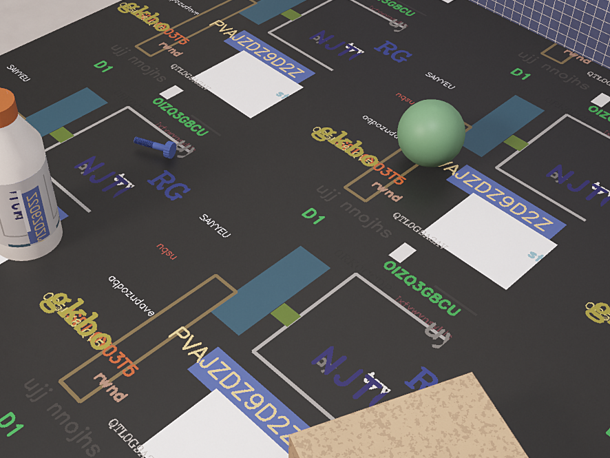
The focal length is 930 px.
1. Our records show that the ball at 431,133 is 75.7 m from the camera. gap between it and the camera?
I think there's been a mix-up: it looks like 75.7 cm, not 75.7 m.
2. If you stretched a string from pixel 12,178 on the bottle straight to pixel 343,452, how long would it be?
About 30.2 cm
